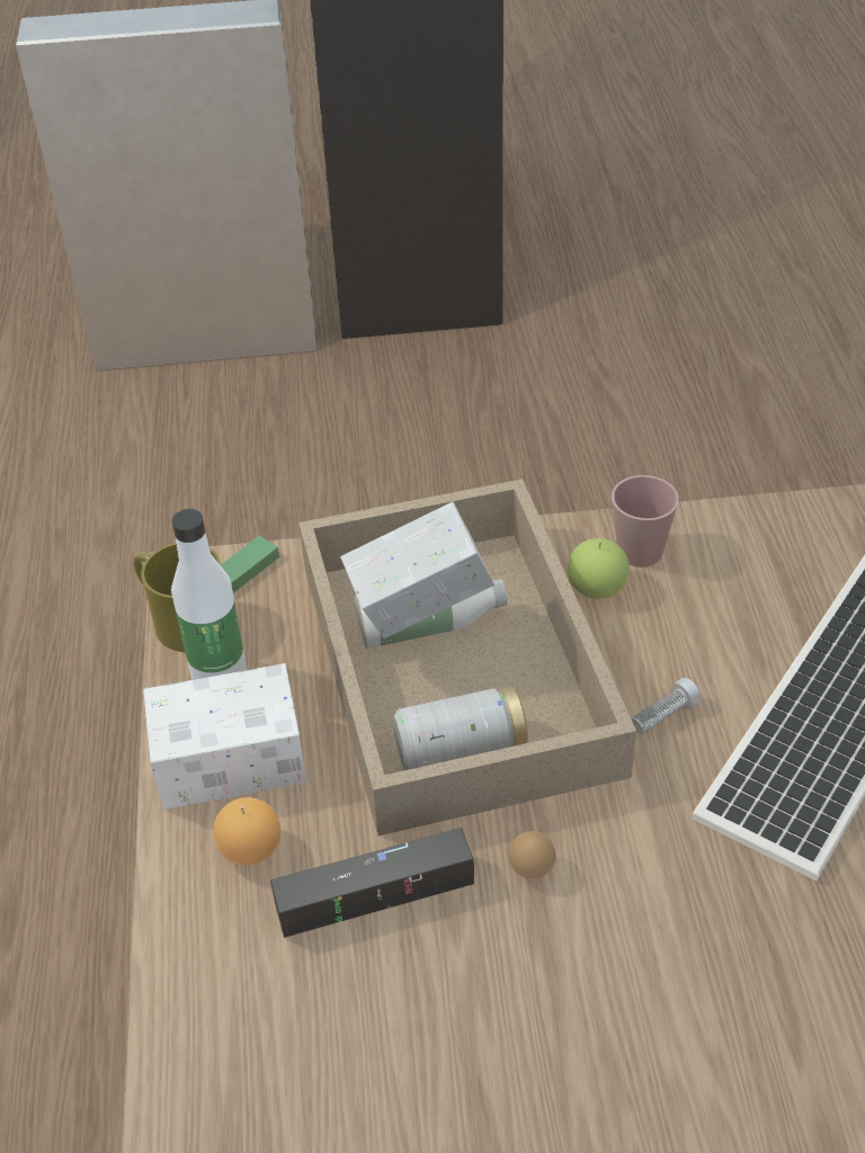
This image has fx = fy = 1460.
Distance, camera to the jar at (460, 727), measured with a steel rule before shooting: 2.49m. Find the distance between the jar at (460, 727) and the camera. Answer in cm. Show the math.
Depth: about 249.0 cm (given)
Answer: 249.0 cm
